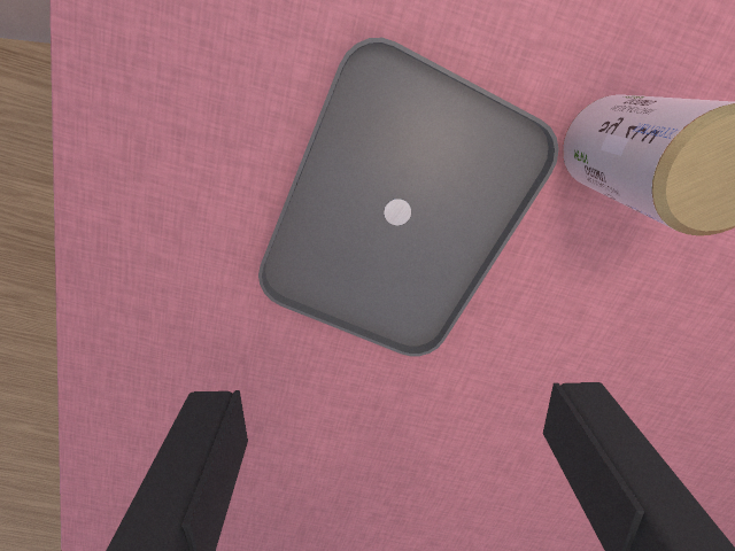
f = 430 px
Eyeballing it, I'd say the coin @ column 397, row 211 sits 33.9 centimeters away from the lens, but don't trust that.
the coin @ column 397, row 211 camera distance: 34.1 centimeters
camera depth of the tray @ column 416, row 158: 32.6 centimeters
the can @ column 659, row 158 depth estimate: 21.4 centimeters
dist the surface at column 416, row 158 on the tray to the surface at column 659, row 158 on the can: 15.9 centimeters
